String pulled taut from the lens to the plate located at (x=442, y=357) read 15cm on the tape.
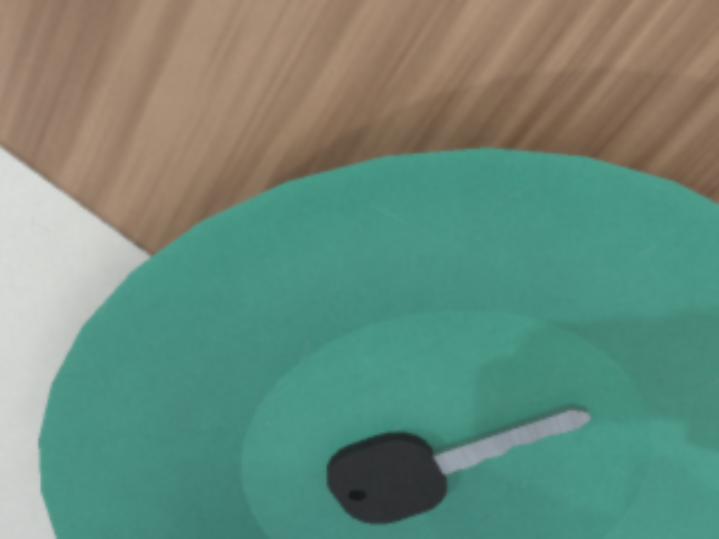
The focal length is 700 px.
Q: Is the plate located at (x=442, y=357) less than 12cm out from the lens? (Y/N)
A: N.
